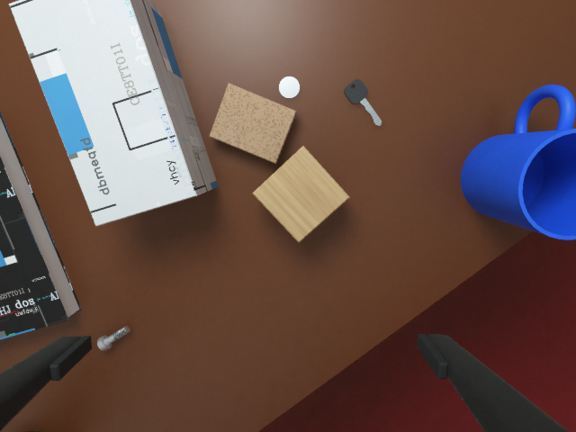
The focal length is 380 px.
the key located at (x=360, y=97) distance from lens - 14.1 in
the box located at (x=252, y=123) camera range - 13.7 in
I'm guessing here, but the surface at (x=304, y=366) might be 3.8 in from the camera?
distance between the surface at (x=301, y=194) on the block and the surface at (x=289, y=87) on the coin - 4.4 in
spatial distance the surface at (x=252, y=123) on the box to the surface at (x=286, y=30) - 3.7 in
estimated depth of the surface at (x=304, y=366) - 16.2 in
